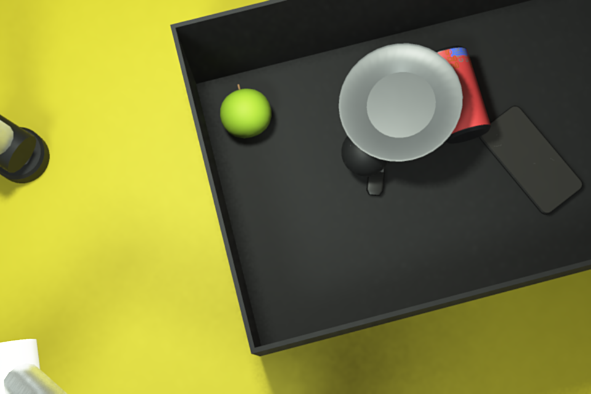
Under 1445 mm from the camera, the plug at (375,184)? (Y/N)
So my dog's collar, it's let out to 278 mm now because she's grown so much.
Y
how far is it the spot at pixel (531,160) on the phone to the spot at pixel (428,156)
143 mm
